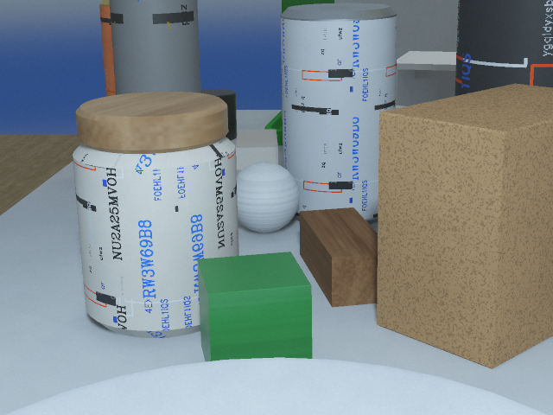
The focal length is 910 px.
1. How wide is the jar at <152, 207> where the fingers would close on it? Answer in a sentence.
The span of the jar at <152, 207> from edge to edge is 3in.
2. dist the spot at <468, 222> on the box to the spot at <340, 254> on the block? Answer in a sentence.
The straight-line distance between the spot at <468, 222> on the box and the spot at <340, 254> on the block is 3in.
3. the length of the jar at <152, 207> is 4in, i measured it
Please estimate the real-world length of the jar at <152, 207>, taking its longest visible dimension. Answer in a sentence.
The longest visible dimension of the jar at <152, 207> is 4in.
